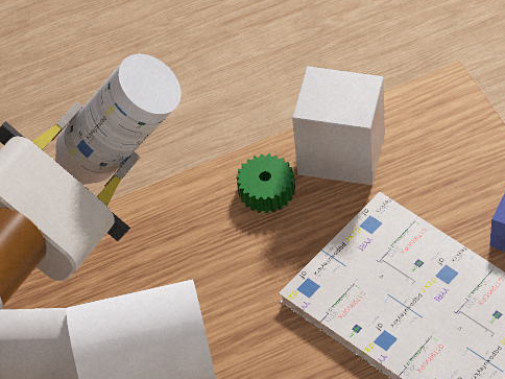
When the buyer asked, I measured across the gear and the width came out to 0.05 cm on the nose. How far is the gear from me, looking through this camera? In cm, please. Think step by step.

0.05 cm can't be right, so I'll go by the picture.
True span ≈ 5.1 cm
Edges: (238, 186), (293, 180)
Apparent span = √((293 − 238)² + (186 − 180)²) = 55 px
Focal length ≈ 1550 px
Depth = focal length × true span ÷ apparent span = 1550 × 5.1 ÷ 55 = 143.7 cm
